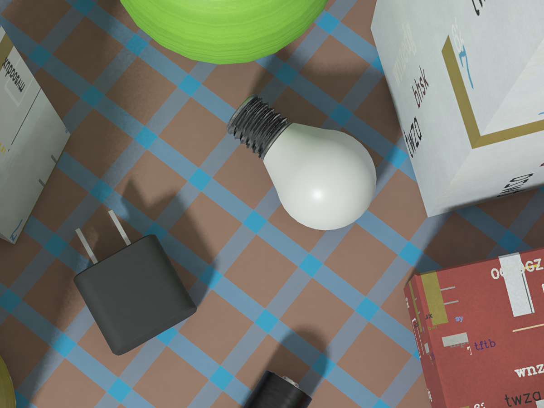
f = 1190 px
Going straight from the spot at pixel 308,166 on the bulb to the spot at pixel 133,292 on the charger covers 7.1 centimetres.
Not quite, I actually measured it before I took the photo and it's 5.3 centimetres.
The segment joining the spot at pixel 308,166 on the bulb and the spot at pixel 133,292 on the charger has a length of 5.3 centimetres.
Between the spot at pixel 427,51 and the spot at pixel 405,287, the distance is 6.9 centimetres.
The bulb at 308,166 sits 28.8 centimetres from the camera.
